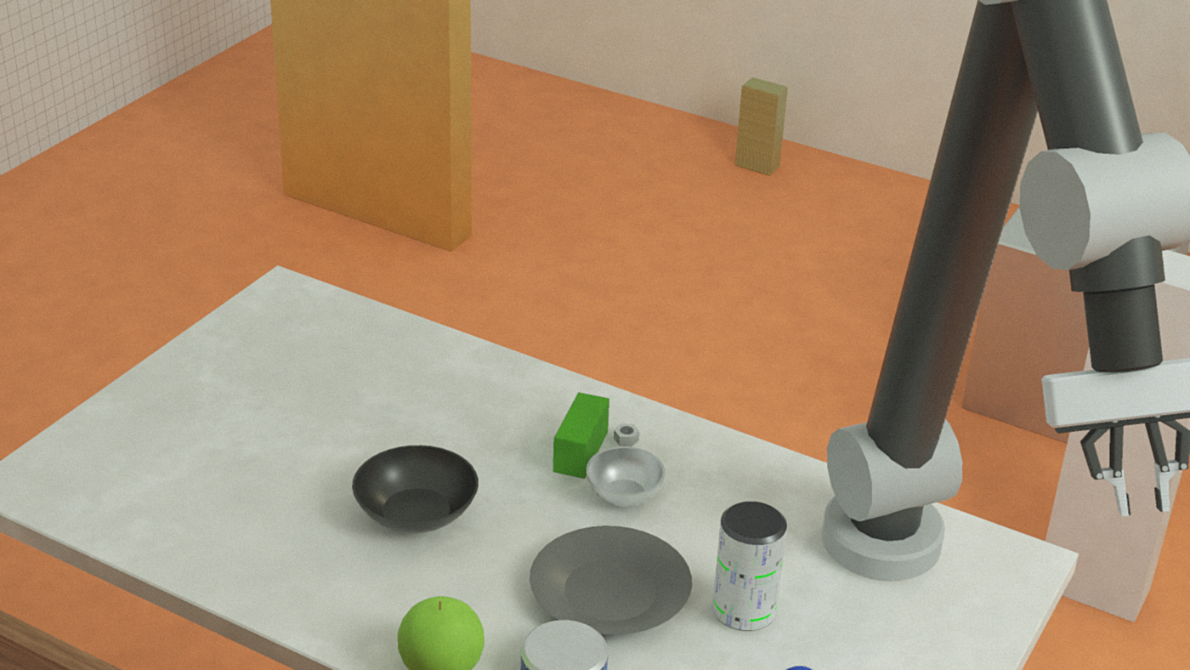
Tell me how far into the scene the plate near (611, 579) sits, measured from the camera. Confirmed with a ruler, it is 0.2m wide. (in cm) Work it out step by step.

Real size ≈ 20.0 cm (from the question)
Edges: (529, 579), (691, 579)
Apparent size = 691 − 529 = 162 px
Focal length ≈ 1810 px
Depth = focal length × real size / apparent size = 1810 × 20.0 / 162 = 223.5 cm
